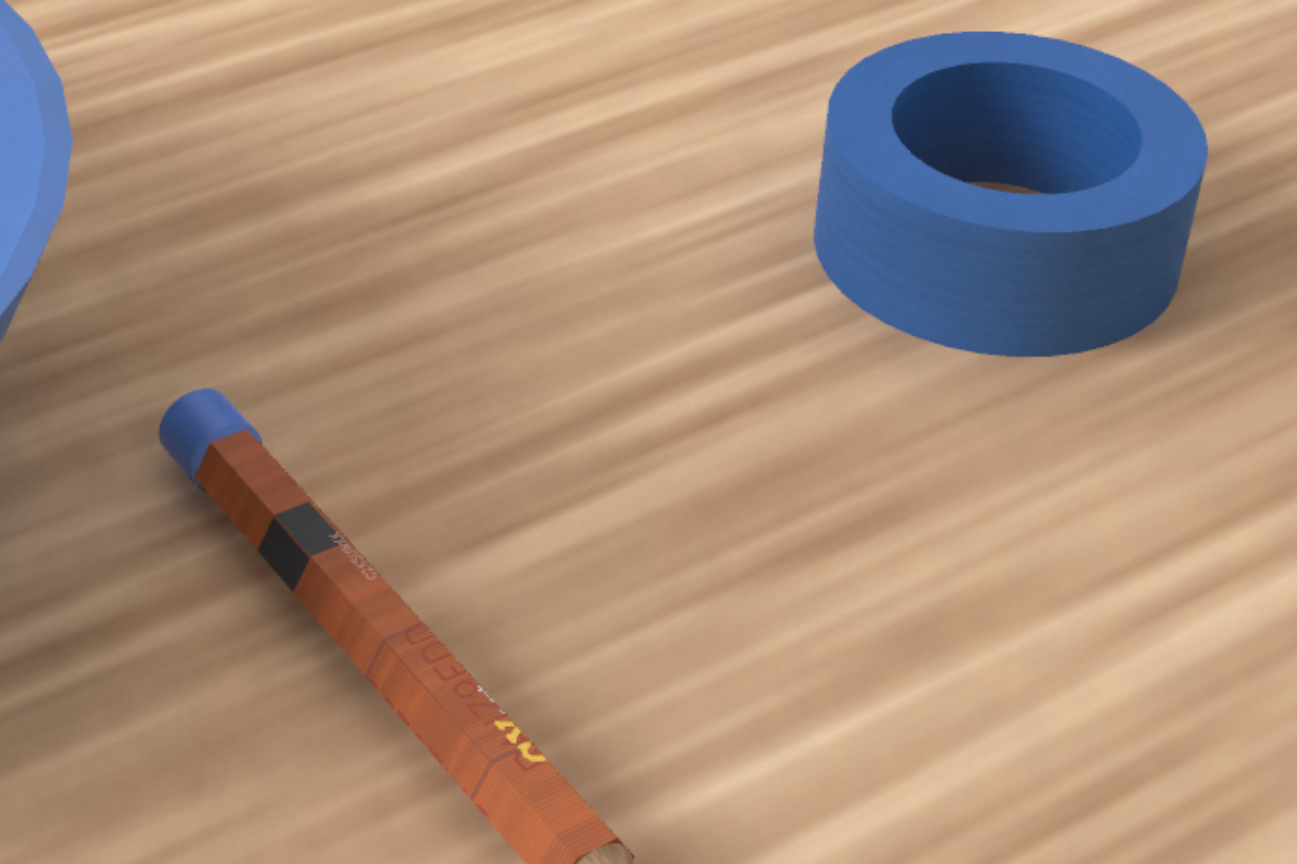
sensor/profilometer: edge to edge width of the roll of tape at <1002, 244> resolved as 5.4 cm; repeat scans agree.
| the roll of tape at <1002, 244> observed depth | 35 cm |
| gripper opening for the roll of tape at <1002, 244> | 5.4 cm |
